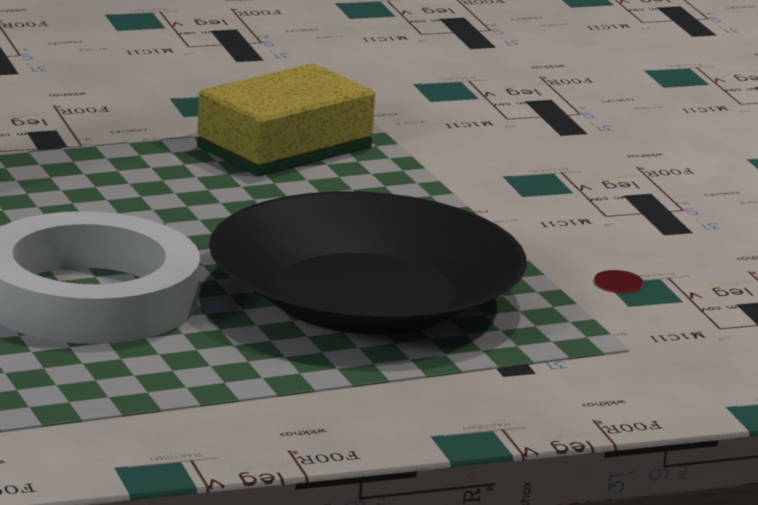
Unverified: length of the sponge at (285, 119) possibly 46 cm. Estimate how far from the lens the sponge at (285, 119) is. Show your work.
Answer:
Real size ≈ 10.3 cm
Edge pixels: (197, 140), (374, 98)
Size in the image = √((374 - 197)² + (140 - 98)²) = 182 px
Focal length ≈ 3250 px
Distance = focal length · real size / size in the image = 3250 · 10.3 / 182 = 183.9 cm
